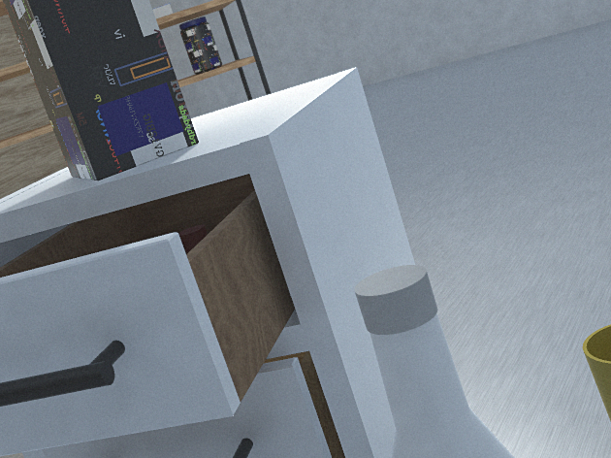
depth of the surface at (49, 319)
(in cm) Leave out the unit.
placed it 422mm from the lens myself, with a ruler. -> 42.2
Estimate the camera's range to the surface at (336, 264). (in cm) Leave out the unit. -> 55.8
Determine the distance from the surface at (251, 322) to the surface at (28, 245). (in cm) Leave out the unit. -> 25.2
